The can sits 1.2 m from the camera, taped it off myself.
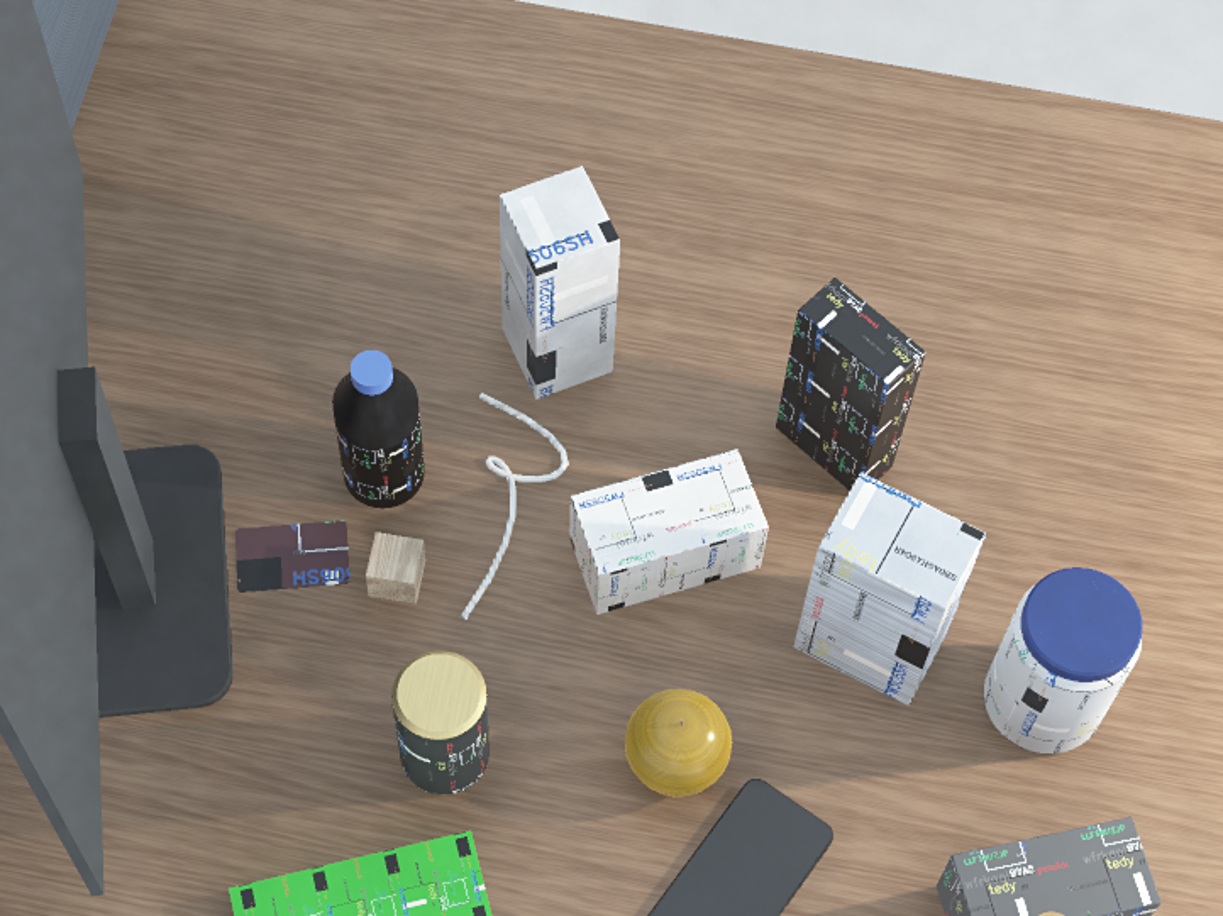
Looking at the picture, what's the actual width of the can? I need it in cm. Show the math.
Distance from the camera = 120.0 cm (from the question)
Opposite edges: (396, 727), (487, 717)
Size in the image = sqrt((487 - 396)**2 + (727 - 717)**2) = 92 px
Focal length ~ 2380 px
Real size = distance from the camera * size in the image / focal length = 120.0 * 92 / 2380 = 4.6 cm
